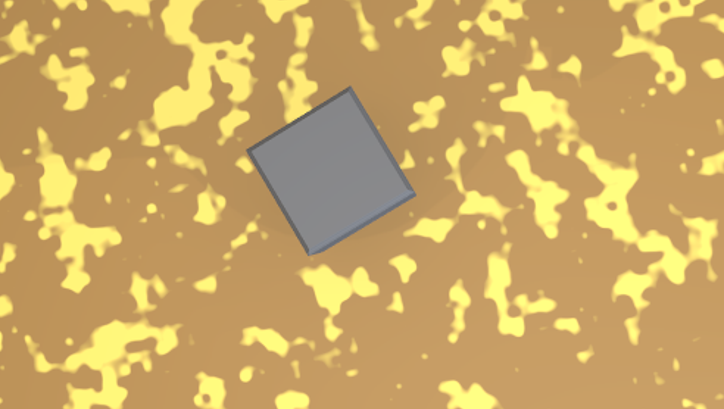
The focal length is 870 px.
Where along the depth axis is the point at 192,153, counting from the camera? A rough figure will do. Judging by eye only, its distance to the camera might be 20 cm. ~23 cm.
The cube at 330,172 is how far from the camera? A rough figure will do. ~20 cm.
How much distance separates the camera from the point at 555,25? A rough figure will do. ~23 cm.
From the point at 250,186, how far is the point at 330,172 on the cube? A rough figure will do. ~4 cm.
